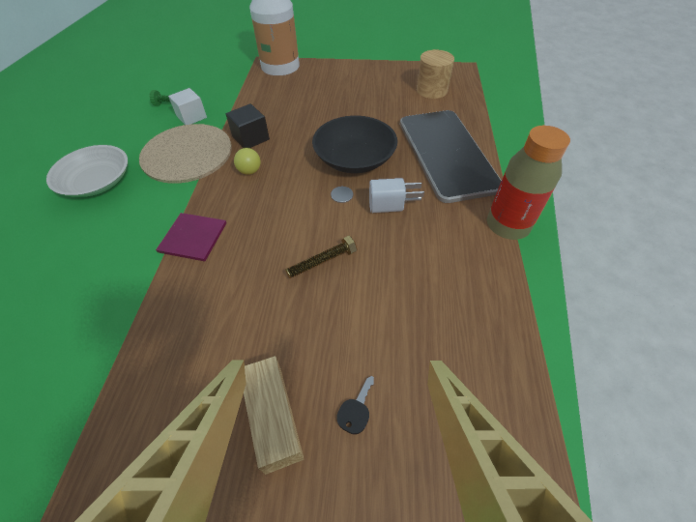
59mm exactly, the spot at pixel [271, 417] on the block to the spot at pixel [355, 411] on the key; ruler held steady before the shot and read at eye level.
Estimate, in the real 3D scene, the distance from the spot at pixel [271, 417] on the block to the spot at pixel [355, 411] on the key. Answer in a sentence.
Between the spot at pixel [271, 417] on the block and the spot at pixel [355, 411] on the key, the distance is 59mm.
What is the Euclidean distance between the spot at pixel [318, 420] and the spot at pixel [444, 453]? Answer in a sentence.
The straight-line distance between the spot at pixel [318, 420] and the spot at pixel [444, 453] is 88mm.
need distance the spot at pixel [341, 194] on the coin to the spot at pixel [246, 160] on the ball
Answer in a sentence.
The straight-line distance between the spot at pixel [341, 194] on the coin and the spot at pixel [246, 160] on the ball is 106mm.
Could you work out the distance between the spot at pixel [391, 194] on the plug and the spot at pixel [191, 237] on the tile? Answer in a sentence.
The spot at pixel [391, 194] on the plug and the spot at pixel [191, 237] on the tile are 195mm apart.
